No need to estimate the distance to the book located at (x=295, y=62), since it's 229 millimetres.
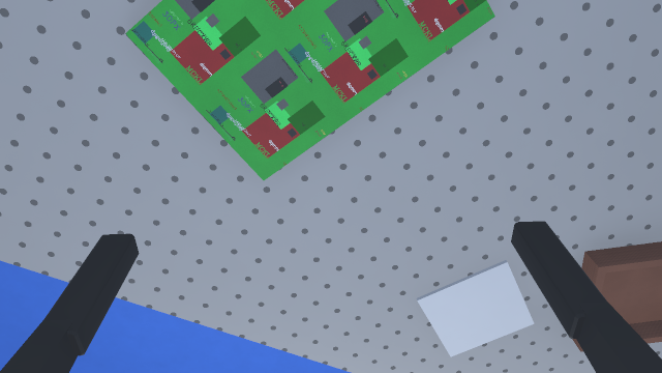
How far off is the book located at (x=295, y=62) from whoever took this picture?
229 millimetres.
